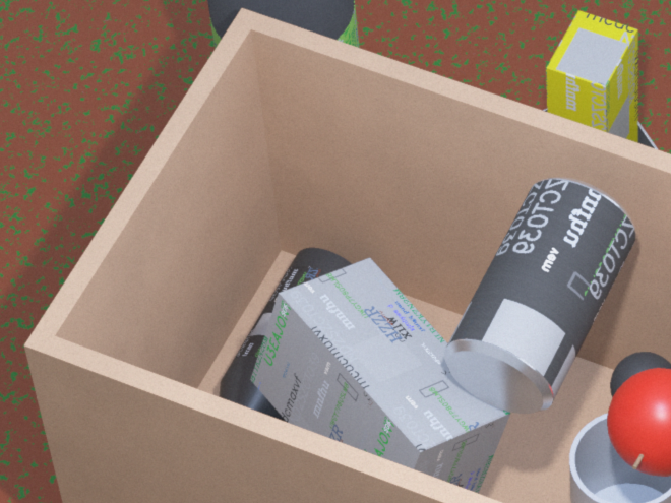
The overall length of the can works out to 13 cm.
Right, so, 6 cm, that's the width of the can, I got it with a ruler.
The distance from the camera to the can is 179 cm.
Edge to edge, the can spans 6 cm.
